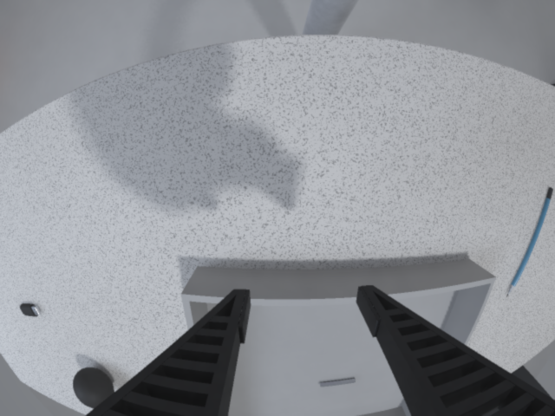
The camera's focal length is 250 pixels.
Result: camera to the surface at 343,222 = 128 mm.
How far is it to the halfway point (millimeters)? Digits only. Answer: 64
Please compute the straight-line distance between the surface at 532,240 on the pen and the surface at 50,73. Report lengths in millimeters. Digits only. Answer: 1487
